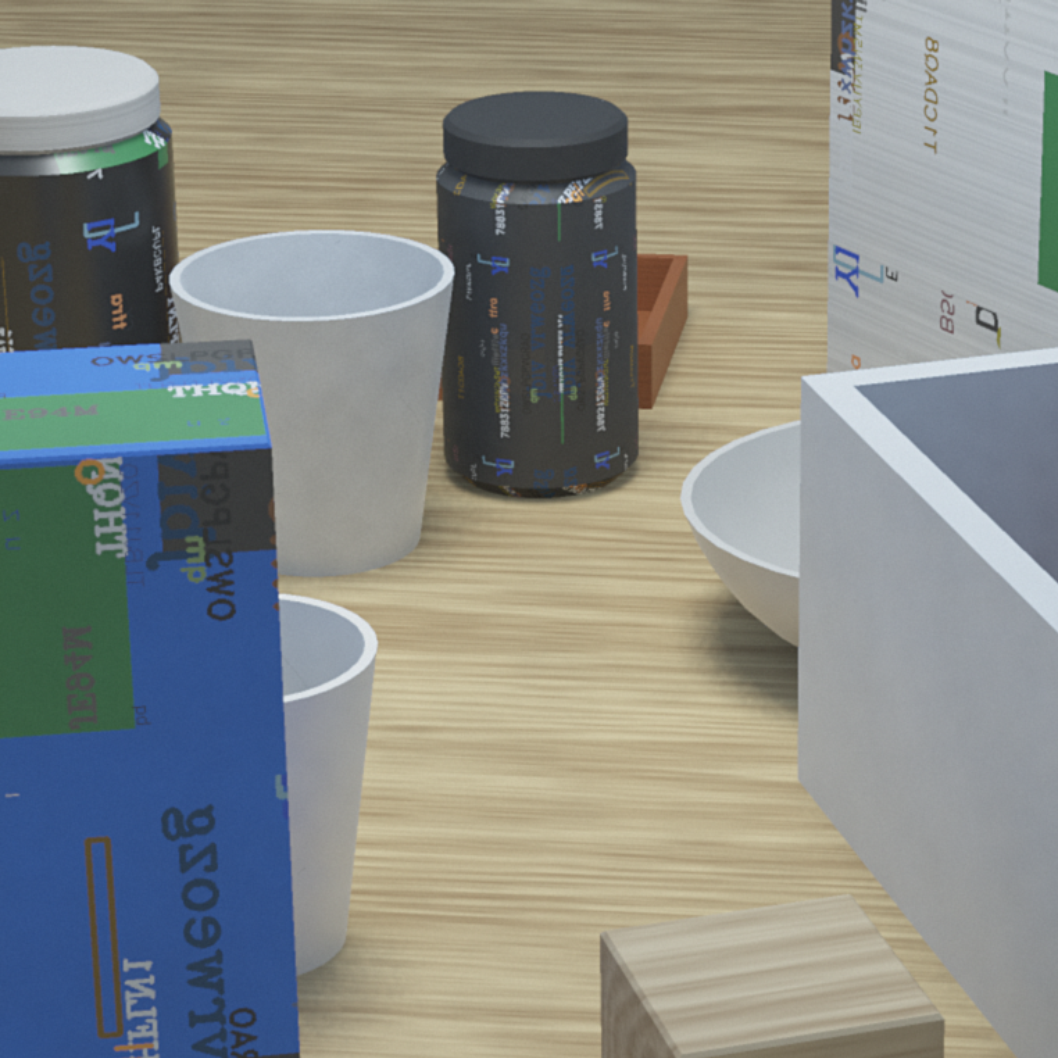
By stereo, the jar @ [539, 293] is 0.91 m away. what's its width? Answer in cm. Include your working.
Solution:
Depth ≈ 91.0 cm (from the question)
Opposite edges: (451, 295), (635, 293)
Span in pixels = √((635 − 451)² + (295 − 293)²) = 184 px
Focal length ≈ 3920 px
True span = depth × span in pixels / focal length = 91.0 × 184 / 3920 = 4.3 cm
